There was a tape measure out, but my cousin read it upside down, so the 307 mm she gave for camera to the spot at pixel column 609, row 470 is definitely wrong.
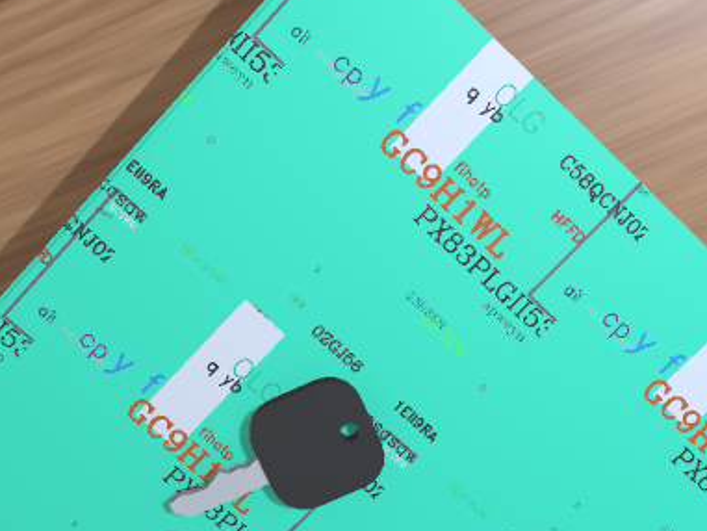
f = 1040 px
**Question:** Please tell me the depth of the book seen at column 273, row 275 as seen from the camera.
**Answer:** 213 mm.

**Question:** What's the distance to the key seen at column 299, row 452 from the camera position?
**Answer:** 218 mm.

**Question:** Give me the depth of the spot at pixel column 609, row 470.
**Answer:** 229 mm.

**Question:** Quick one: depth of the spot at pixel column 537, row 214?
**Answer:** 216 mm.

